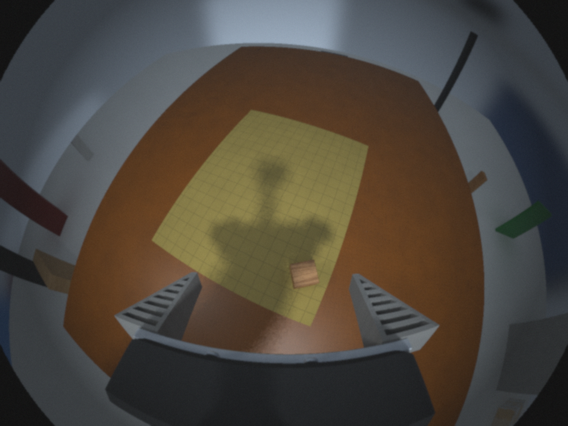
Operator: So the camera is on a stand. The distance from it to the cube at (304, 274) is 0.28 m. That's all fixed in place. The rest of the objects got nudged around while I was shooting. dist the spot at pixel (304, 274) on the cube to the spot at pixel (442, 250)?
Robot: around 0.334 m
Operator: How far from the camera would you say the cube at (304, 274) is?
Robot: 0.28 m
